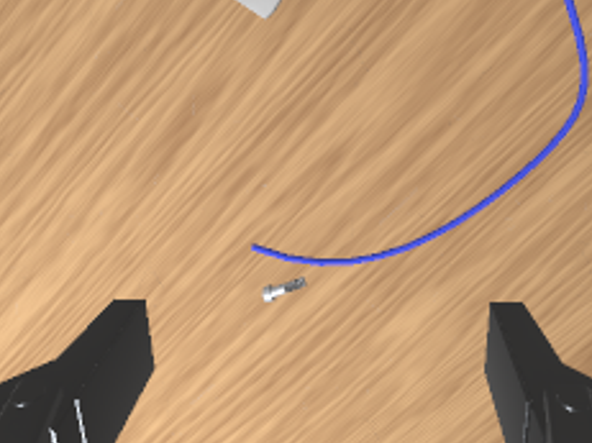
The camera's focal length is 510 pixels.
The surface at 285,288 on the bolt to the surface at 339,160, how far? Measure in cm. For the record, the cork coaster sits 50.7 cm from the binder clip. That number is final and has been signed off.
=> 11.1 cm.
